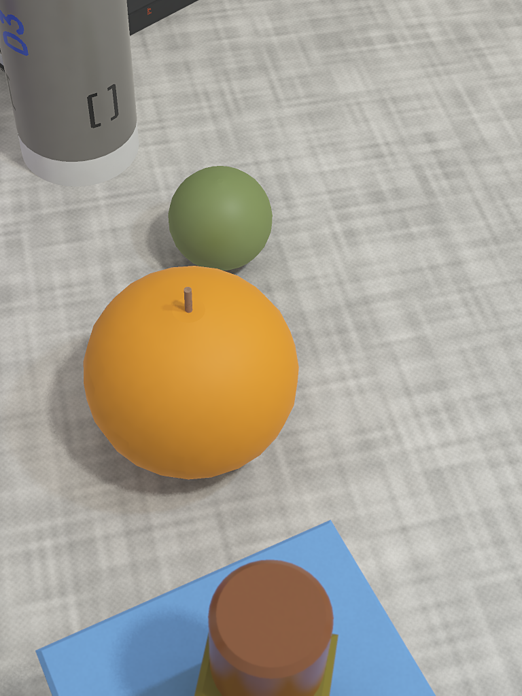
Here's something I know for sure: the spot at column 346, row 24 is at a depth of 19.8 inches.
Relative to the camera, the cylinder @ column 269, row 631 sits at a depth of 6.3 inches.
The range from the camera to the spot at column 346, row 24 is 19.8 inches.
